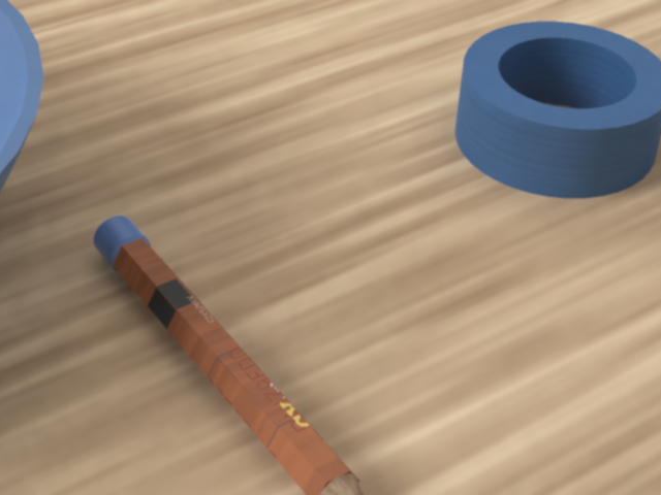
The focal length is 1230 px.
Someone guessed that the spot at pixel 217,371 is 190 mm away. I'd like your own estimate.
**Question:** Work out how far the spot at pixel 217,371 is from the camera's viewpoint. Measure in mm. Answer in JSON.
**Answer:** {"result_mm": 226}

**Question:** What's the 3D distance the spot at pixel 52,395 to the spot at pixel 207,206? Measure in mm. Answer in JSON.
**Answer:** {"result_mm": 64}

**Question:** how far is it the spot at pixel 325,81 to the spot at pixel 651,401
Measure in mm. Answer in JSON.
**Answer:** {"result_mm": 127}

